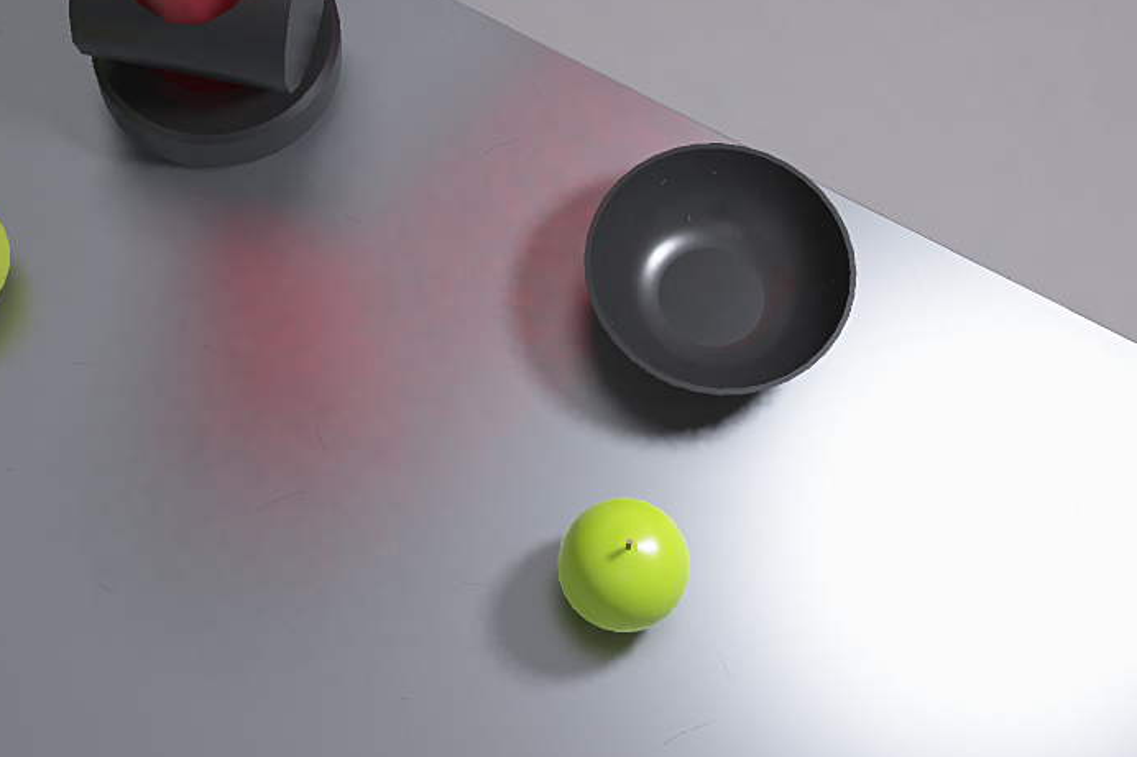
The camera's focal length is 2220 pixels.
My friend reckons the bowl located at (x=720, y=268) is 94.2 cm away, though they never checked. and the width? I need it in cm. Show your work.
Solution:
Depth ≈ 112.9 cm
Opposite edges: (585, 269), (855, 269)
Size in the image = 855 - 585 = 270 px
Real size = depth · size in the image / focal length = 112.9 · 270 / 2220 = 13.7 cm
